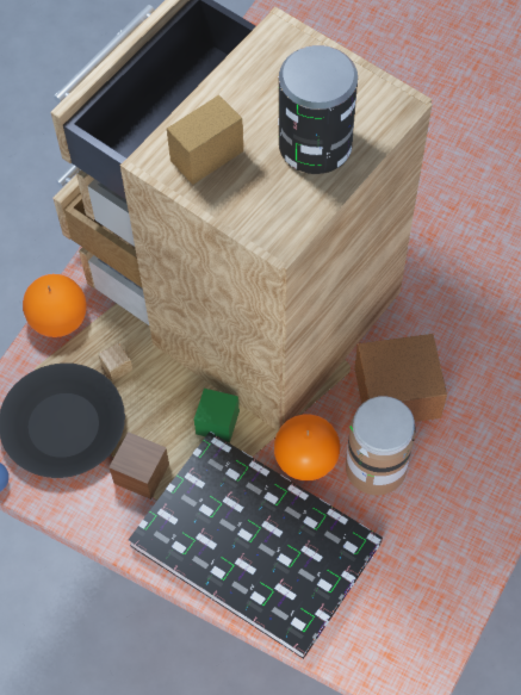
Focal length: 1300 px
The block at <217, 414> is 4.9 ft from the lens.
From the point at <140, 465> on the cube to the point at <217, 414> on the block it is 0.4 ft.
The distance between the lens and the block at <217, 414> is 4.9 ft.
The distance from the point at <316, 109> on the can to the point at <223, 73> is 0.6 ft.
